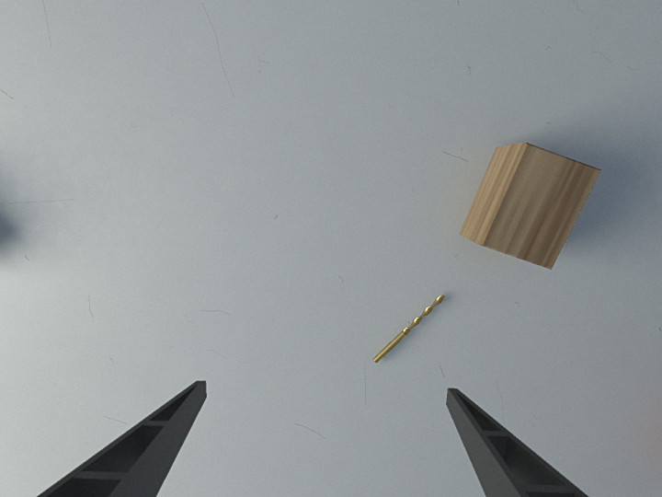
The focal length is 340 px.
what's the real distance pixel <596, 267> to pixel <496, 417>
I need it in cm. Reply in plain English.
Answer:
Measured point to point, pixel <596, 267> and pixel <496, 417> are 11.8 centimeters apart.
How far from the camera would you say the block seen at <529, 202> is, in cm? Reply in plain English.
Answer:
The block seen at <529, 202> is at a depth of 17.1 centimeters.
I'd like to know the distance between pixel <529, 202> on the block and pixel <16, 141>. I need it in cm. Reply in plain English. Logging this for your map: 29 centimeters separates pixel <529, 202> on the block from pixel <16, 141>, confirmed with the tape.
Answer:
Straight-line distance, pixel <529, 202> on the block to pixel <16, 141>: 29 centimeters.
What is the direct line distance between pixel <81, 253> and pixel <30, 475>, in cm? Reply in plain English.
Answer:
Going straight from pixel <81, 253> to pixel <30, 475> covers 18.1 centimeters.
